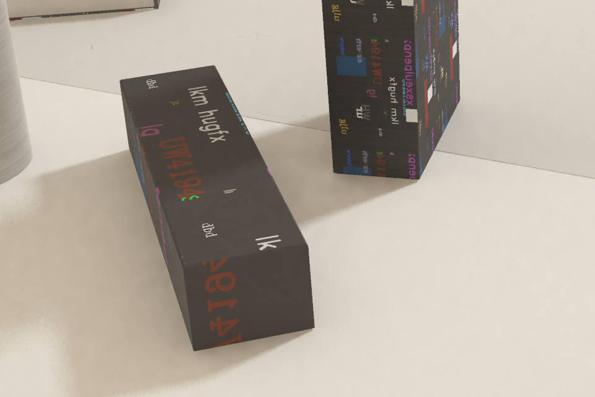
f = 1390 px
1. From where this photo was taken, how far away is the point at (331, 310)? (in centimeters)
About 52.8 cm from the camera.
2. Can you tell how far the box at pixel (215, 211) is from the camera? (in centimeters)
The depth is 52.8 cm.
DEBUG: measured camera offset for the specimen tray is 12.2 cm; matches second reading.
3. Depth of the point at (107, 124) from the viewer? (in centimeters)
Depth: 69.7 cm.
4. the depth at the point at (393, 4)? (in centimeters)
It's 58.2 cm away.
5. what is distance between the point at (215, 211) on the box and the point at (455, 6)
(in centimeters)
Around 19.5 cm.
